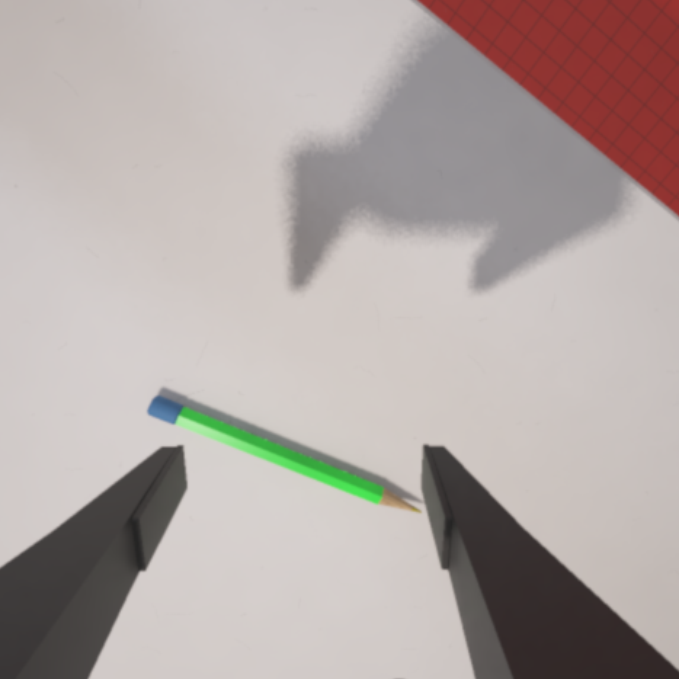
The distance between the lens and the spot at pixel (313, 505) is 0.231 m.
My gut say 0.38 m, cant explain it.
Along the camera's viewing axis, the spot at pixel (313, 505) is 0.231 m out.
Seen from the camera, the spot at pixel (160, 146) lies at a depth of 0.177 m.
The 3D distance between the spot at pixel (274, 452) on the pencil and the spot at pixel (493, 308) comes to 0.112 m.
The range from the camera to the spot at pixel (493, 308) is 0.197 m.
